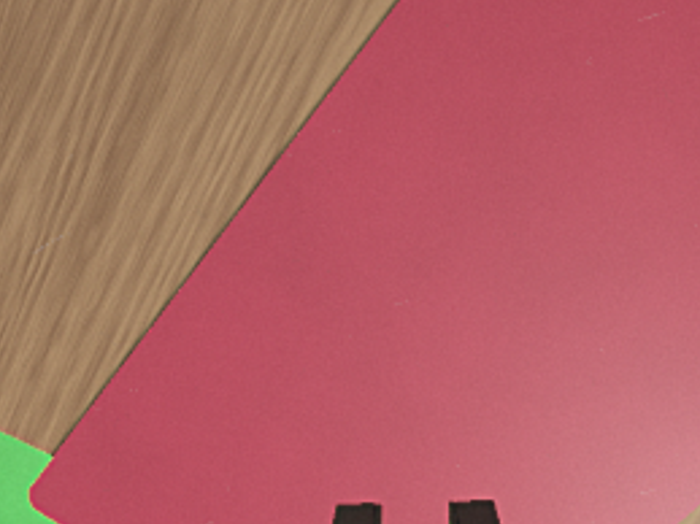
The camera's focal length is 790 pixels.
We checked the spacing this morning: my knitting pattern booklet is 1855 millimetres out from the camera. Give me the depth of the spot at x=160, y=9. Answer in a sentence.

Seen from the camera, the spot at x=160, y=9 lies at a depth of 336 millimetres.

